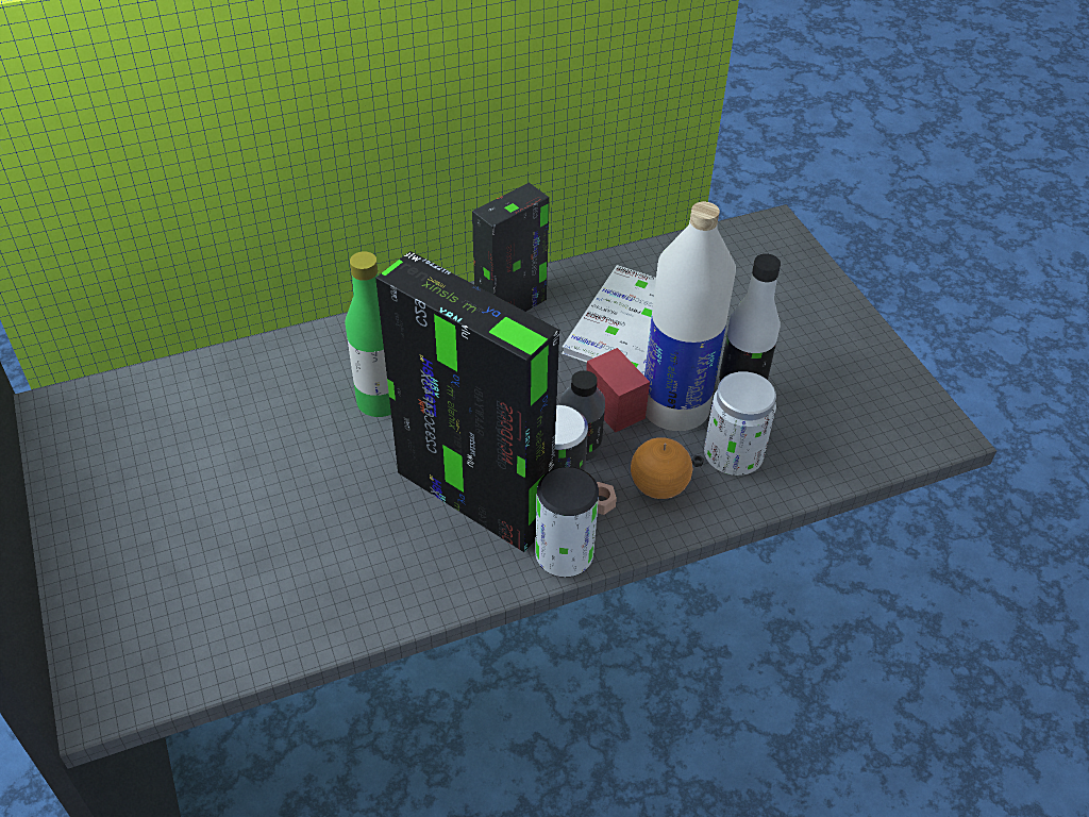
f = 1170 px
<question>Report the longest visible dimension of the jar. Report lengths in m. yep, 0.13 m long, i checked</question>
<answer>0.13 m.</answer>
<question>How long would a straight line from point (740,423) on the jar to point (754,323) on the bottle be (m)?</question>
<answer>0.13 m.</answer>
